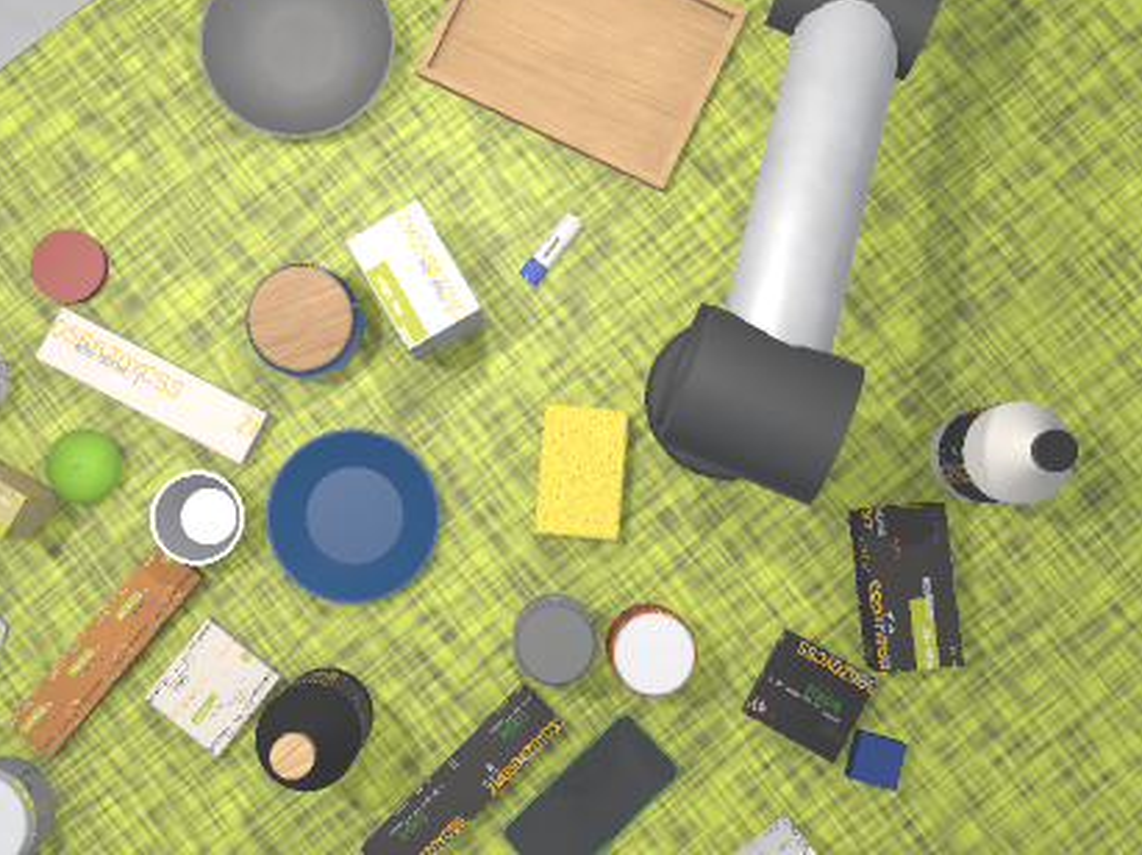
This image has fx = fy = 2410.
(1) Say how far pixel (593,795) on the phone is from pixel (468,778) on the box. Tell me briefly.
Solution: About 0.11 m, straight-line.
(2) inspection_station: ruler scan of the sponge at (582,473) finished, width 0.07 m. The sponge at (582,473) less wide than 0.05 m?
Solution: nope
